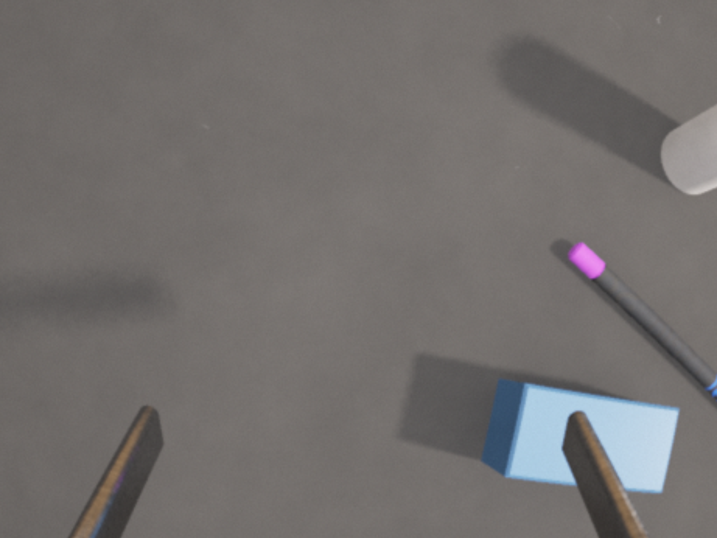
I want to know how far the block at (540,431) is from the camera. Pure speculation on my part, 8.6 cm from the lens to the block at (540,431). 19.2 cm
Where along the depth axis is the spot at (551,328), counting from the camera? 22.7 cm
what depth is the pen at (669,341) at 22.3 cm
